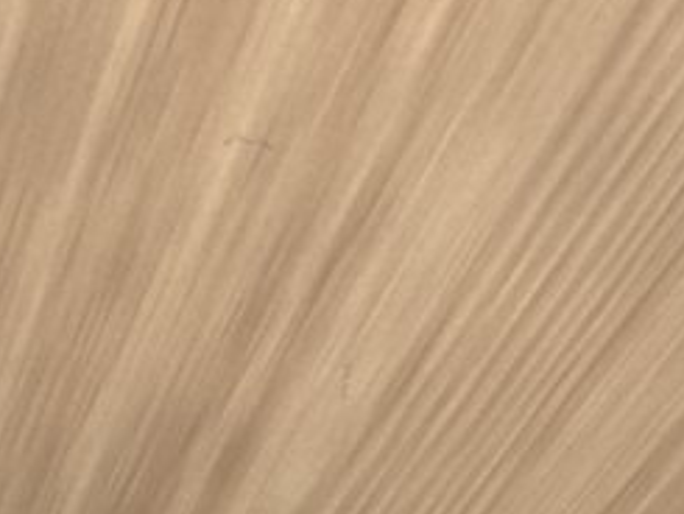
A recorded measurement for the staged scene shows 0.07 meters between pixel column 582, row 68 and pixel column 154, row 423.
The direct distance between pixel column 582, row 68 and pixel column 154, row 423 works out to 0.07 meters.
